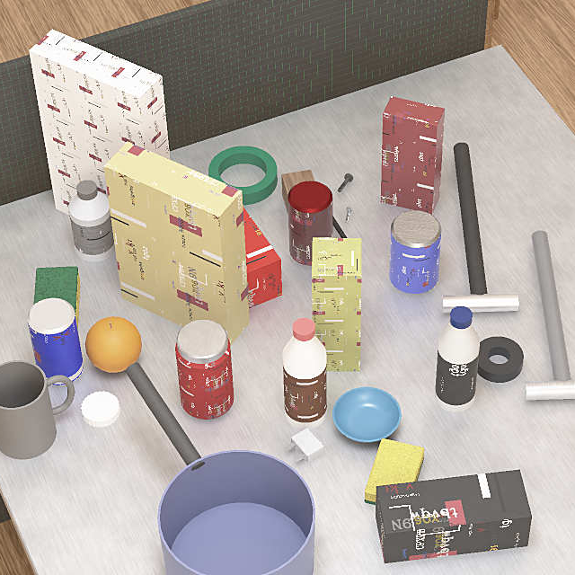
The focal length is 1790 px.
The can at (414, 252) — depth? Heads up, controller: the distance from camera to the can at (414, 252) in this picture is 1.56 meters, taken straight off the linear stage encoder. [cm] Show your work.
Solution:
Distance from the camera ≈ 156.0 cm (from the question)
Answer: 156.0 cm
